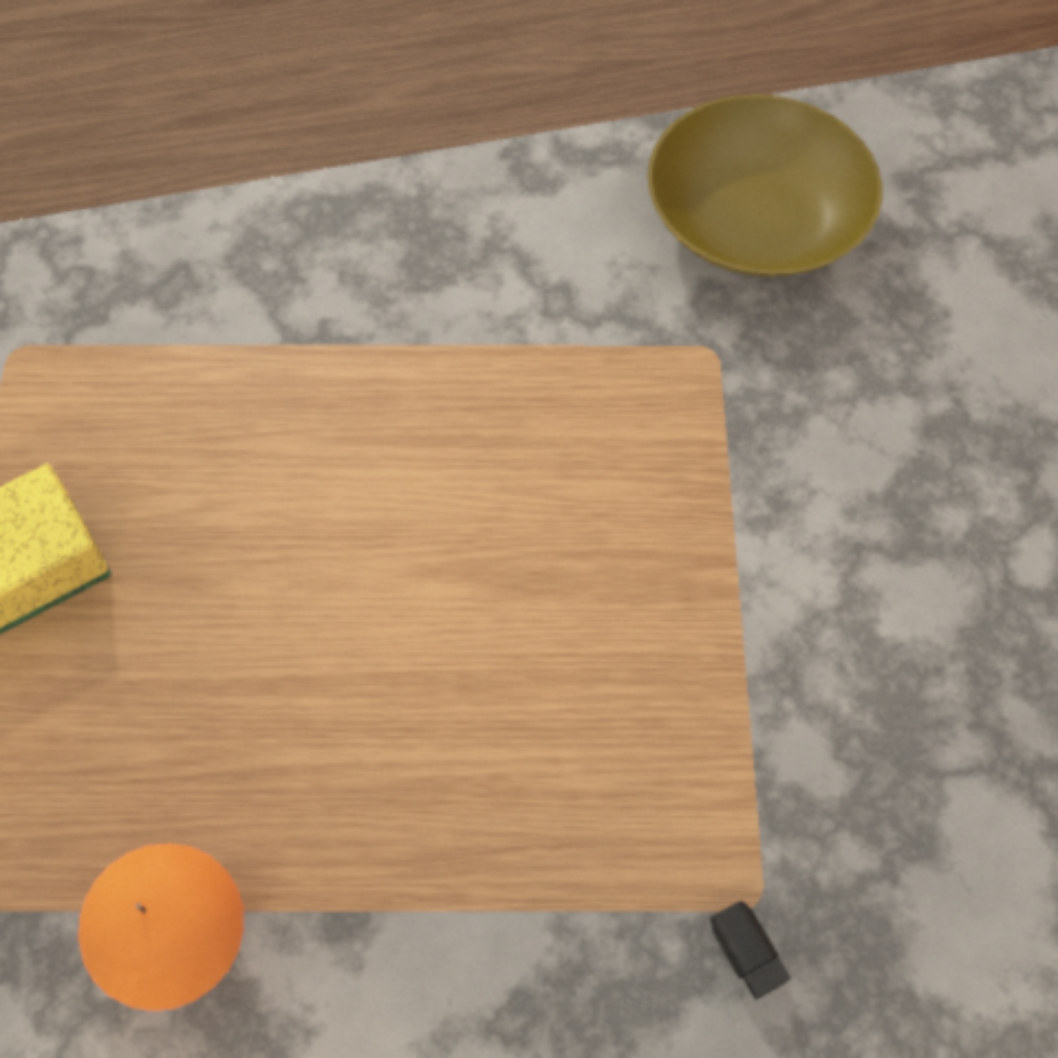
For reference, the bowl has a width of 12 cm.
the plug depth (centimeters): 52
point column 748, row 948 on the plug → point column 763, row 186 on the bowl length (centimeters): 40
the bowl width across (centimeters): 12
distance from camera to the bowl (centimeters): 71
